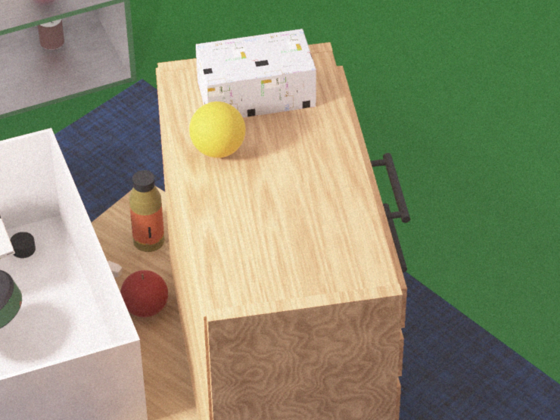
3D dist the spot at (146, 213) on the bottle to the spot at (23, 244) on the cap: 0.18 metres
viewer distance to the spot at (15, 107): 4.03 metres
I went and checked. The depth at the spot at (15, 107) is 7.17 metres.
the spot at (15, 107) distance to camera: 7.17 metres
